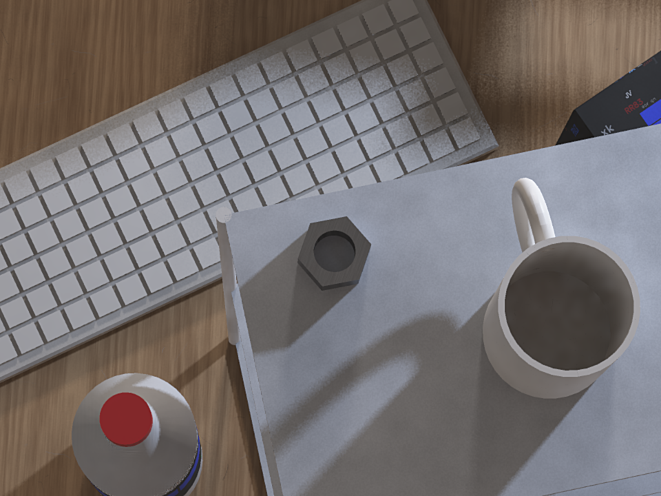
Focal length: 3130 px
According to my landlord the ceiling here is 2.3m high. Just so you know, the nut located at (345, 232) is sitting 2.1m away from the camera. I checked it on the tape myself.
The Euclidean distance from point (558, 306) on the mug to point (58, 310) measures 0.8m.
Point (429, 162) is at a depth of 2.9m.
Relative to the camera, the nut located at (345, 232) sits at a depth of 2.1m.
